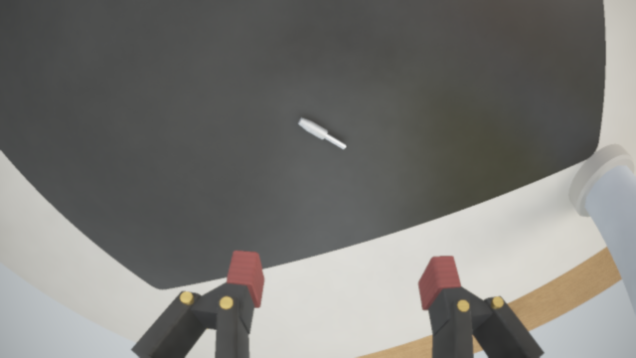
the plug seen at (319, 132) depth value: 0.205 metres
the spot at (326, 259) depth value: 0.319 metres
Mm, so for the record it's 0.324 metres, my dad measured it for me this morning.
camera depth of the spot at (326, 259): 0.324 metres
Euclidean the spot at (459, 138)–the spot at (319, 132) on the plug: 0.109 metres
